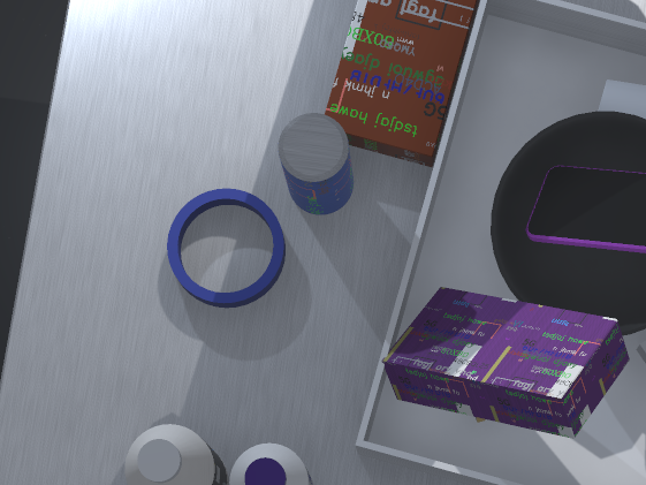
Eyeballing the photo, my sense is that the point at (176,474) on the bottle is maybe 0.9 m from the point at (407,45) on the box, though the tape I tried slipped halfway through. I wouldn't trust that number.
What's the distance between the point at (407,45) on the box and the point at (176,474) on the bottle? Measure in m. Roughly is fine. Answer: 0.4
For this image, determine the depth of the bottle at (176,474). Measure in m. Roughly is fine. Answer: 1.6
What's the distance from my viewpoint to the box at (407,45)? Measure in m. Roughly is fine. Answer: 1.8
